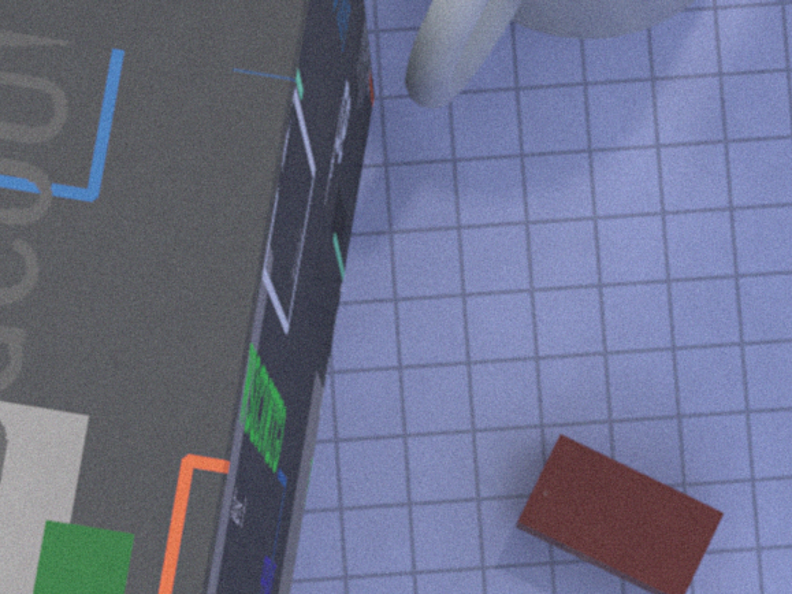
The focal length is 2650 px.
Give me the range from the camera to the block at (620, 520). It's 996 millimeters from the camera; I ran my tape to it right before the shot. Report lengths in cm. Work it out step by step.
Distance from the camera ~ 99.6 cm (your figure)
So the depth is 99.6 cm.
